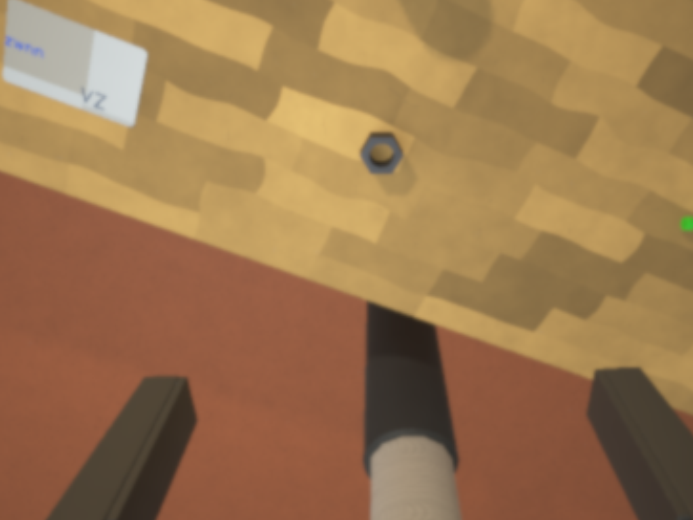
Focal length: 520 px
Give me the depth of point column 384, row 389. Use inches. 20.6 in
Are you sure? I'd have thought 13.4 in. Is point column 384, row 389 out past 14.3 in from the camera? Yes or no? yes
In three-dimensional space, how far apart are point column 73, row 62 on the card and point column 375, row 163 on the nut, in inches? 8.1 in
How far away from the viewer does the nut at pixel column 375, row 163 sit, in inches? 14 in
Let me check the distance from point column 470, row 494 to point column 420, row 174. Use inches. 53.8 in
